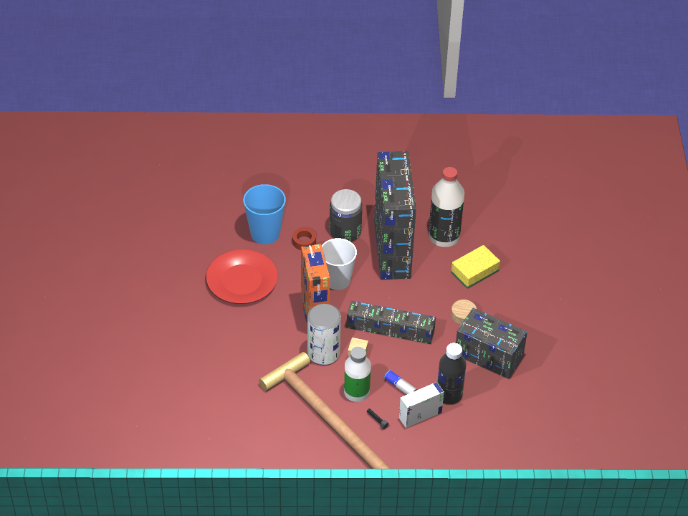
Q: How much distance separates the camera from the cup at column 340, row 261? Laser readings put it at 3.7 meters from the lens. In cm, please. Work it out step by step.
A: Distance from the camera ≈ 370.0 cm (from the question)
There's nothing to calculate: the depth is 370.0 cm.
